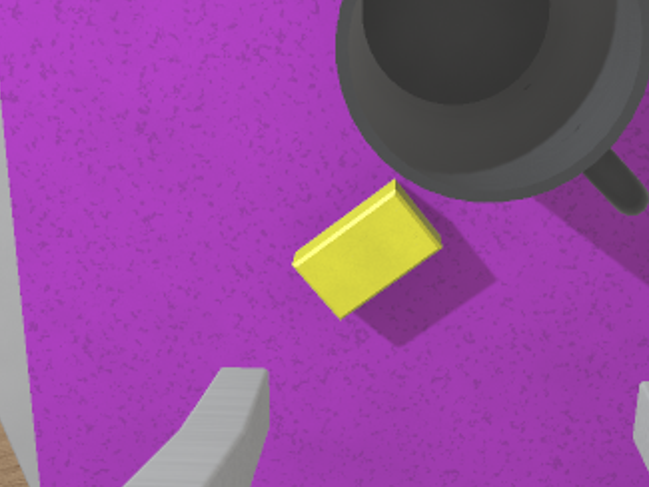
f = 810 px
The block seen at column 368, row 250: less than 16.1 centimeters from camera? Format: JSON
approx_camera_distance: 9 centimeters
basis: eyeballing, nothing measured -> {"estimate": false}
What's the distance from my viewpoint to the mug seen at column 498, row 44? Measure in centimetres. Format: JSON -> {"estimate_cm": 28.6}
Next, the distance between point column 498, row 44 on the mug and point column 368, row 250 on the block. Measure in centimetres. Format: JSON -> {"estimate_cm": 8.9}
